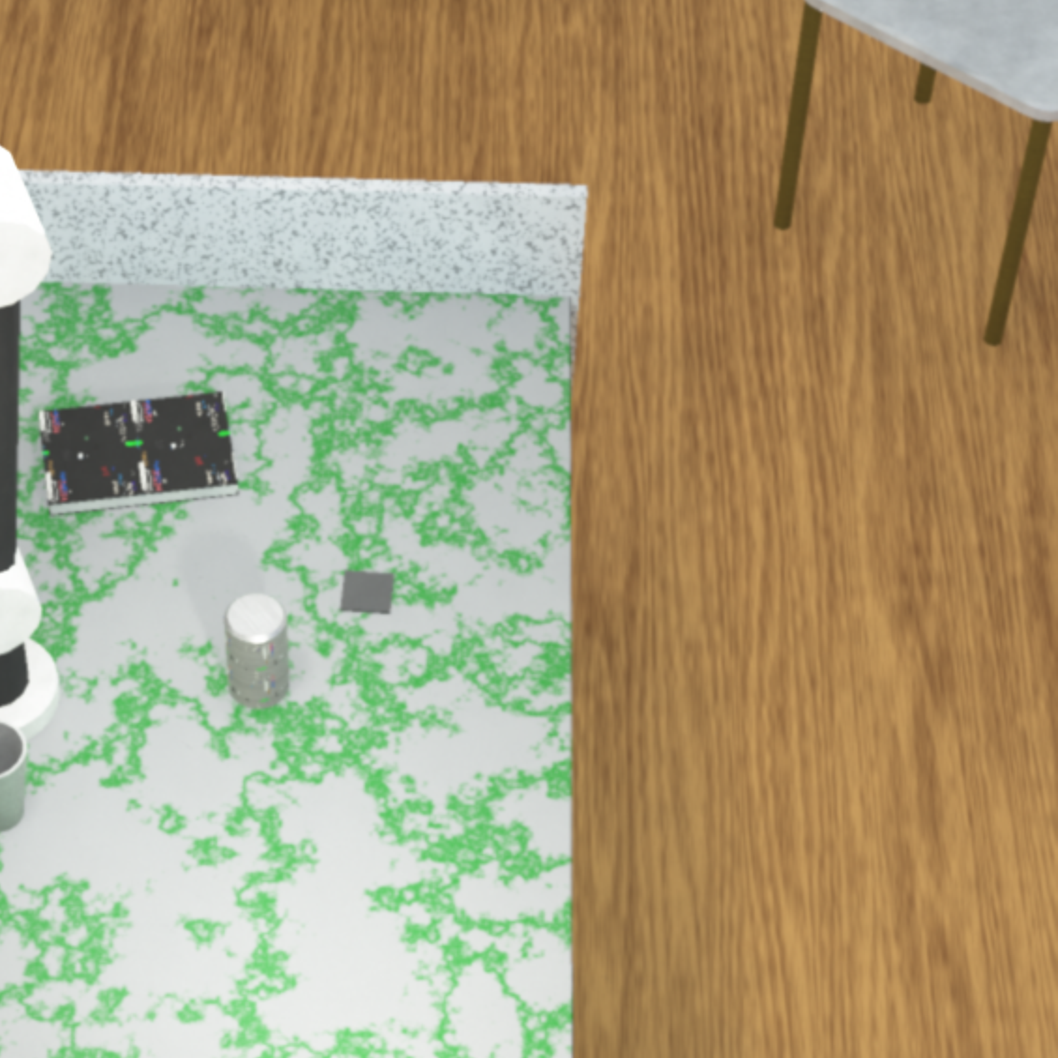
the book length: 0.22 m
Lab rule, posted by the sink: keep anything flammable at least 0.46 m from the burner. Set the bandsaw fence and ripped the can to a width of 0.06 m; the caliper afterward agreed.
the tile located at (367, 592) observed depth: 3.14 m
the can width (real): 0.06 m
